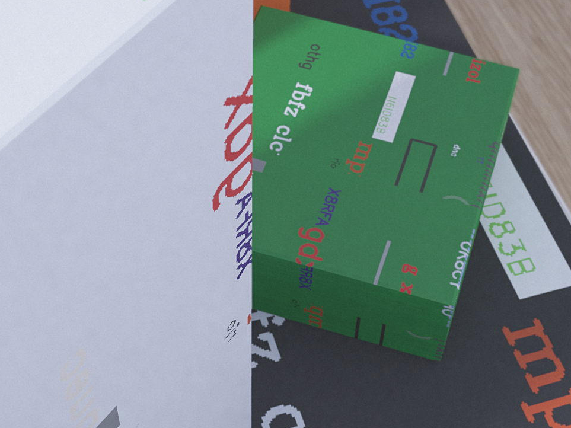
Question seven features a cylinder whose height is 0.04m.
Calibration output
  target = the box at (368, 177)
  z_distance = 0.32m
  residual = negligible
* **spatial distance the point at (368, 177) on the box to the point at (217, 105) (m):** 0.13
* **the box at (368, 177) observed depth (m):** 0.32
